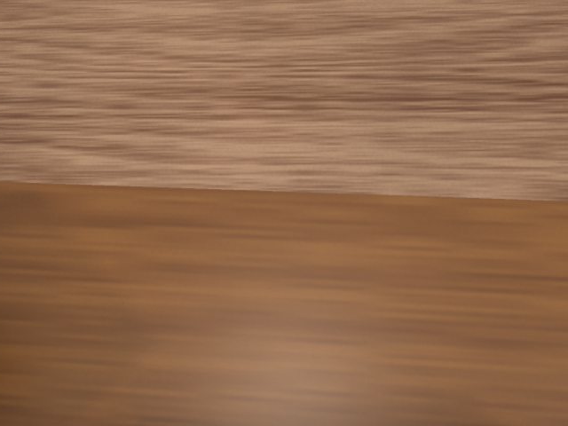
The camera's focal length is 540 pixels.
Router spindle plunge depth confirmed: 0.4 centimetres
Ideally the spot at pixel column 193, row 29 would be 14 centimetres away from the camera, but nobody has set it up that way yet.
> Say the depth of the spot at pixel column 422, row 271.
14.8 centimetres
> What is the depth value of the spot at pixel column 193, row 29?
17.3 centimetres
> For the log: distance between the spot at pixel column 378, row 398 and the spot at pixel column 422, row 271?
3.5 centimetres
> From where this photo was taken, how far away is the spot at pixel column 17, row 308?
15 centimetres
